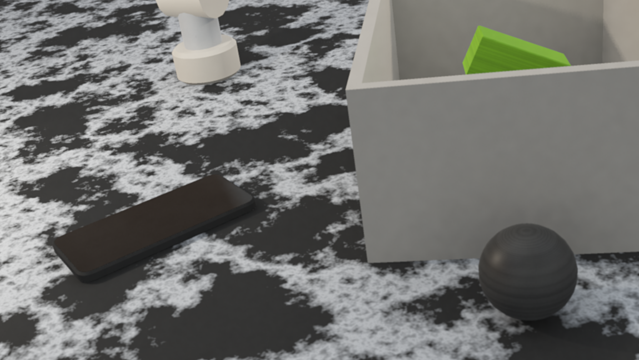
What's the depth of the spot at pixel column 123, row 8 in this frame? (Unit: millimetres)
1223
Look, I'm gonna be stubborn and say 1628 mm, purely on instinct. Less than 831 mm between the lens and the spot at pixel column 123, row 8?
no
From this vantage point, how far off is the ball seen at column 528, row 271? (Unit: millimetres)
437
